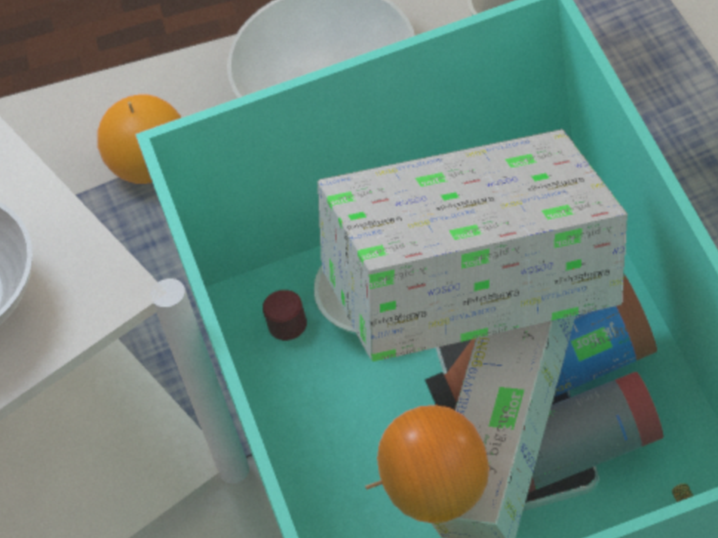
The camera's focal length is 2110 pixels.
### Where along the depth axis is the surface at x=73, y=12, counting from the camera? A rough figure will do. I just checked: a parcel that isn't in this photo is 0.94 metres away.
2.7 metres

